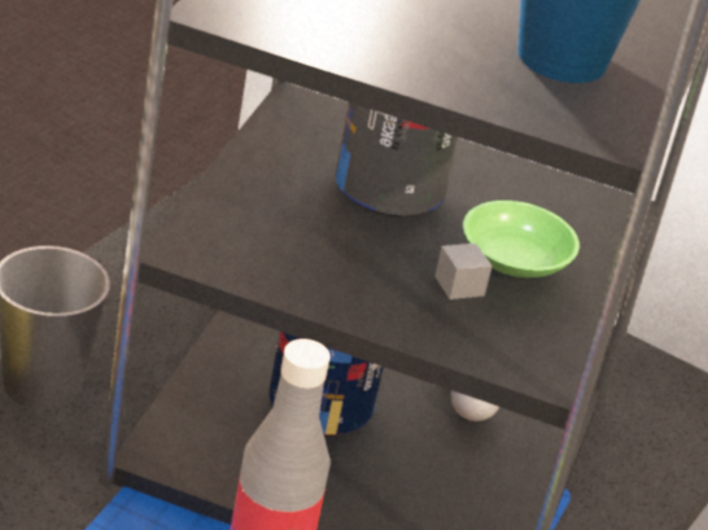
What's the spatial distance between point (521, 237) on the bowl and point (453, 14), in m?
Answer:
Looks like 0.21 m.
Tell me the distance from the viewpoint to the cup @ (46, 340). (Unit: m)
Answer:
It's 1.47 m away.
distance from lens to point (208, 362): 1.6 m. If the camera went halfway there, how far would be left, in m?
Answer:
That would be 0.8 m.
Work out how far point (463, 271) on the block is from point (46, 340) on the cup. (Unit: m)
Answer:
Straight line: 0.34 m.
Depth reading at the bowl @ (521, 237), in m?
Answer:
1.46 m from the camera.
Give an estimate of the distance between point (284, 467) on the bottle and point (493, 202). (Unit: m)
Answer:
It comes to 0.29 m.
